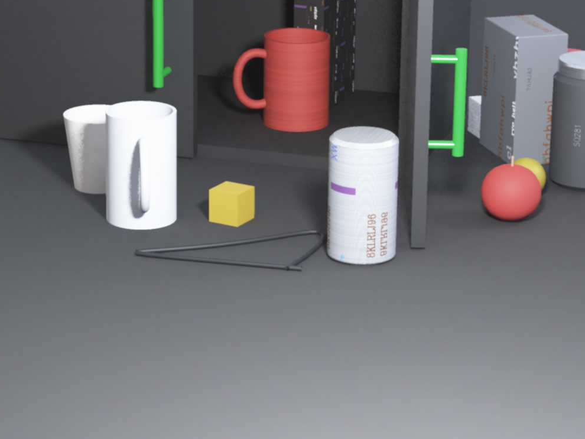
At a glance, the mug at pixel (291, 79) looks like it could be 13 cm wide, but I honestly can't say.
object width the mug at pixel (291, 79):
11 cm
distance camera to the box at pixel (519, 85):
246 cm
